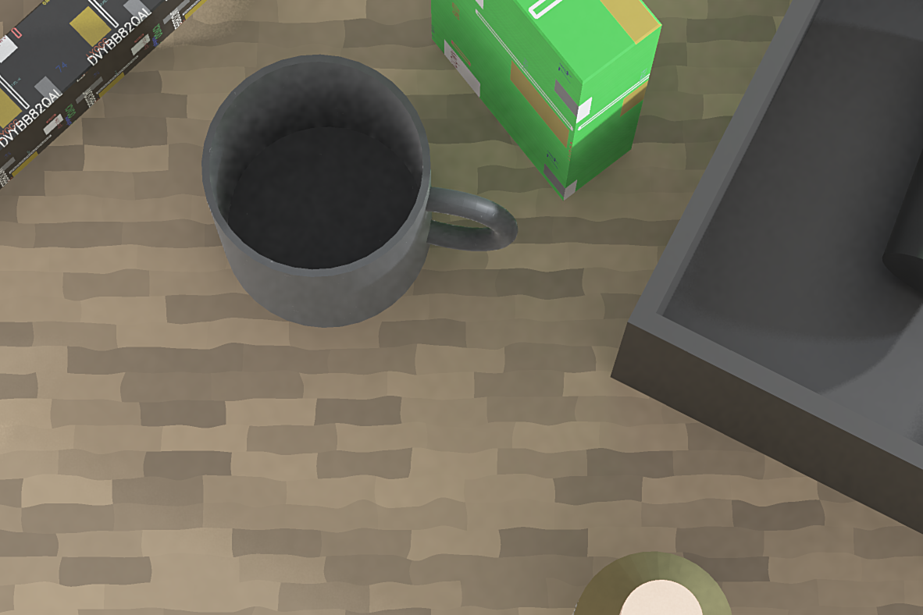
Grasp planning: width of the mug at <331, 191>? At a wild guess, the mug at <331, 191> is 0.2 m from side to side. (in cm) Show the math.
Depth ≈ 113.0 cm
Edge pixels: (222, 242), (425, 135)
Span in pixels = √((425 − 222)² + (242 − 135)²) = 229 px
Focal length ≈ 2880 px
Physical span = depth × span in pixels / focal length = 113.0 × 229 / 2880 = 9.0 cm
